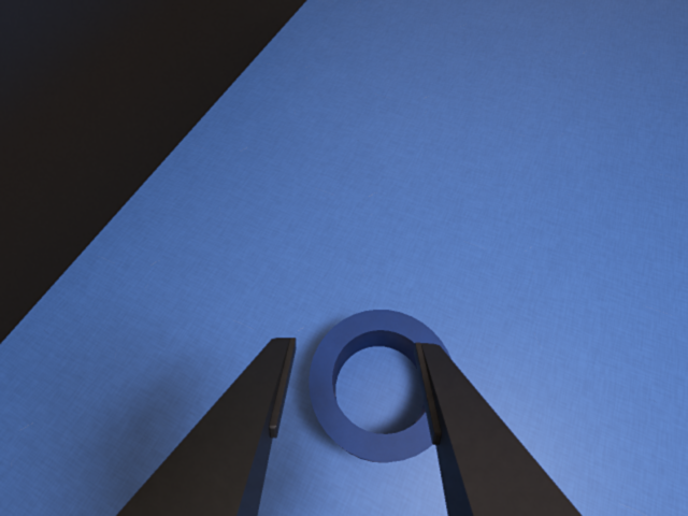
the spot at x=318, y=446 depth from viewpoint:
0.312 meters
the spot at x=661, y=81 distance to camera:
0.501 meters
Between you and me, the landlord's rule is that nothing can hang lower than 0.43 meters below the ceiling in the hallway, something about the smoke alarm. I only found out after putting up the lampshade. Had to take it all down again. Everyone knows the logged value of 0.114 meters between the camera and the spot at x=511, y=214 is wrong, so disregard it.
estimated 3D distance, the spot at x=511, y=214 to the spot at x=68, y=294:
0.466 meters
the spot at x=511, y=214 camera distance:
0.412 meters
